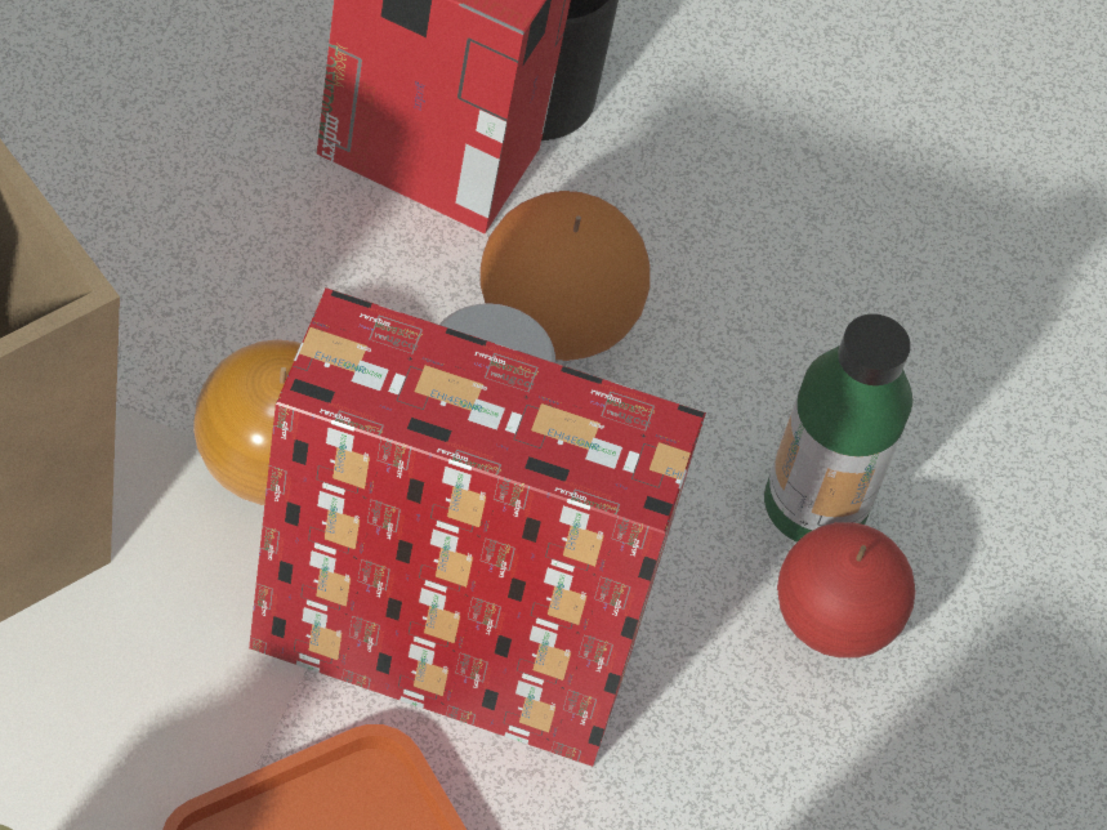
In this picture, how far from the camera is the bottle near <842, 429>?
~4.9 ft
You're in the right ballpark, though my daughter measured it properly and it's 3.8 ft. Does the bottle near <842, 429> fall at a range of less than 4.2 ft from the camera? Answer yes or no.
Yes
